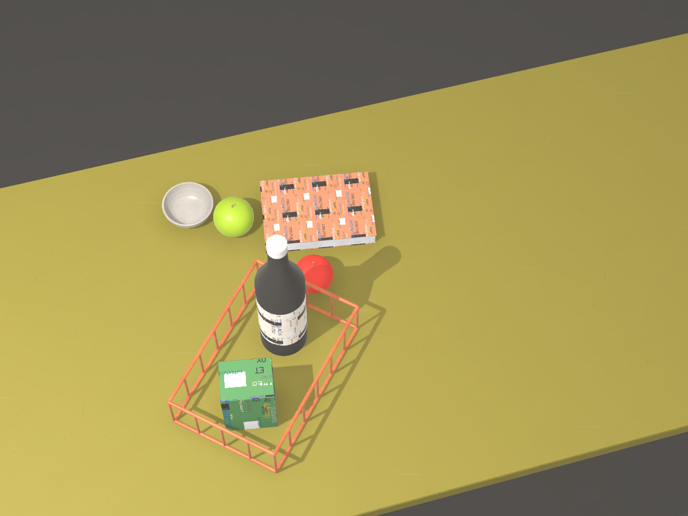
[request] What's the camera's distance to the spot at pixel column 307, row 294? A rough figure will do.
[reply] 2.1 m.
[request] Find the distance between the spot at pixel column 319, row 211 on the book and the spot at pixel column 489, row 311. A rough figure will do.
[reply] 0.3 m.
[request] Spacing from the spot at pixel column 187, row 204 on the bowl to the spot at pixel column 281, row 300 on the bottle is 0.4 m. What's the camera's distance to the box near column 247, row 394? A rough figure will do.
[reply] 2 m.
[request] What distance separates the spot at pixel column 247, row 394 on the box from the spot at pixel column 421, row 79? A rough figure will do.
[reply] 1.5 m.
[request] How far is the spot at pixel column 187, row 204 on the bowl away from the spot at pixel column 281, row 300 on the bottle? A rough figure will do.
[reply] 0.4 m.
